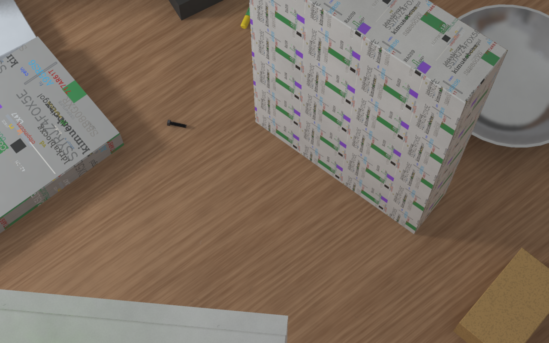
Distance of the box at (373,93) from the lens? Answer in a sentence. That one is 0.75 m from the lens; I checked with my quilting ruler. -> It's 0.75 m away.
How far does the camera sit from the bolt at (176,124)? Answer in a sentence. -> That's 0.969 m.
